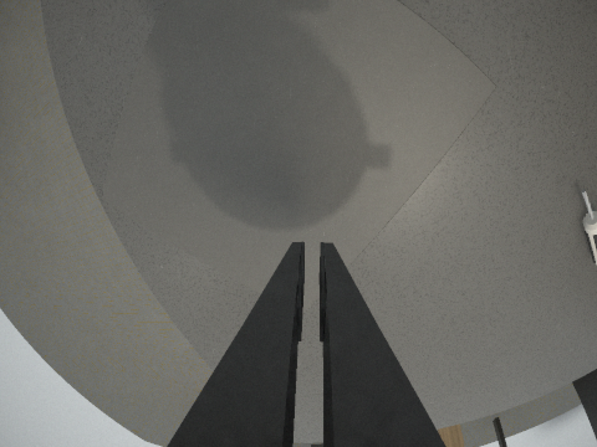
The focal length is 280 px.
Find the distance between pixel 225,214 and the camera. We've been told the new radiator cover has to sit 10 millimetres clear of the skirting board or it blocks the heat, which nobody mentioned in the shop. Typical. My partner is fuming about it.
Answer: 148 millimetres
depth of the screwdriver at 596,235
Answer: 132 millimetres
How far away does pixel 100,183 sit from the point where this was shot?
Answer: 179 millimetres
